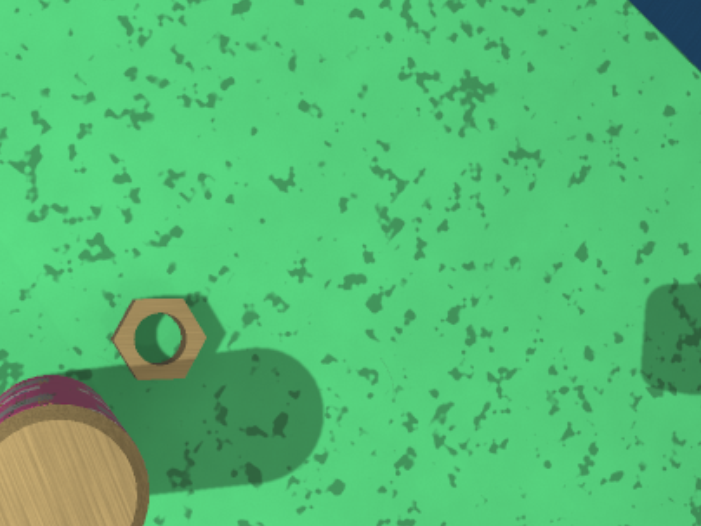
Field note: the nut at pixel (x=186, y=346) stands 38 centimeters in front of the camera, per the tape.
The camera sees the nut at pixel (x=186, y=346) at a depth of 38 centimeters.
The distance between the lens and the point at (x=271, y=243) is 40.6 centimeters.
